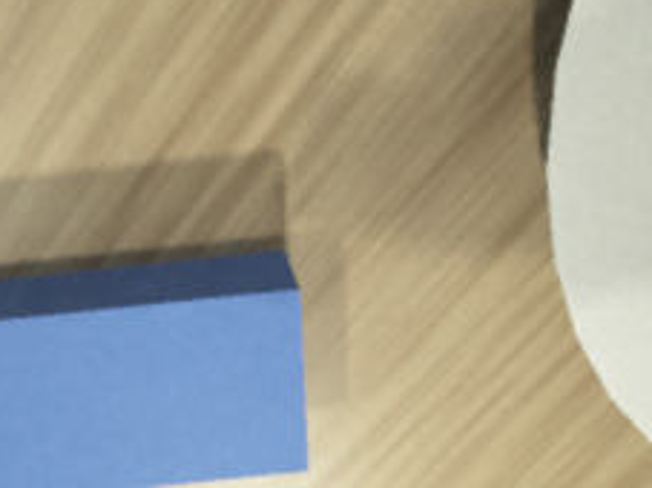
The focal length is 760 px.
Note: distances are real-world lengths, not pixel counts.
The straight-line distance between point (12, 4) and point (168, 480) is 0.126 m.
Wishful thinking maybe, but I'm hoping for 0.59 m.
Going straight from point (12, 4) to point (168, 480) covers 0.126 m.
